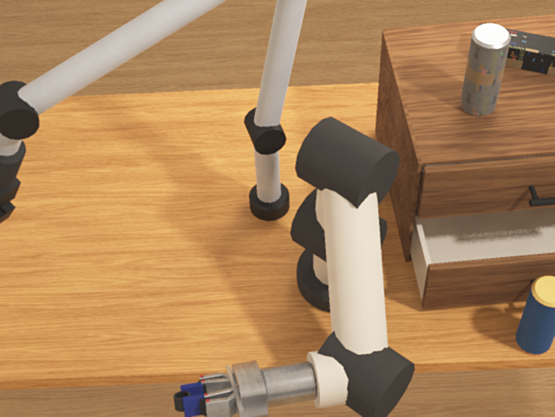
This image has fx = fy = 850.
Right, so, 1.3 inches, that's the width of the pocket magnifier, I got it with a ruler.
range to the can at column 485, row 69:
47 inches
